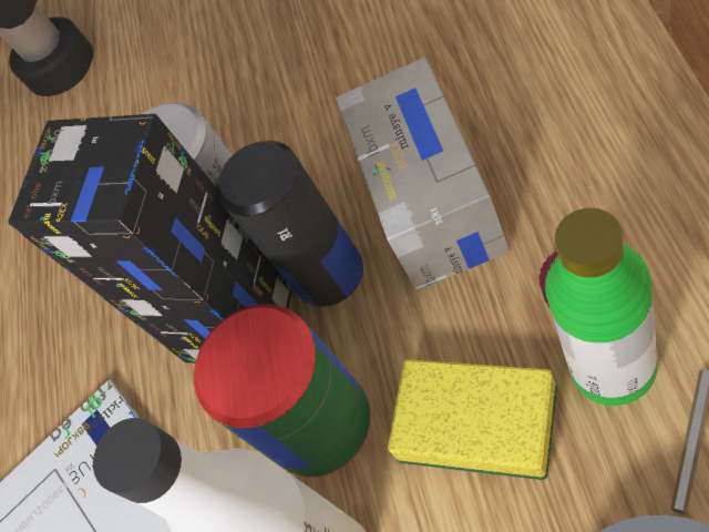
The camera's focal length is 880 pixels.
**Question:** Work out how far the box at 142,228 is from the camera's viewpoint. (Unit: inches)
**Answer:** 18 in

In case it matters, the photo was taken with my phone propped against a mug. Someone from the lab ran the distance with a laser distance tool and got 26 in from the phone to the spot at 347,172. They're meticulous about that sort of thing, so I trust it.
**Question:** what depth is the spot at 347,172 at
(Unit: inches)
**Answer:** 26 in

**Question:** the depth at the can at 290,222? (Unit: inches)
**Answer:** 20 in

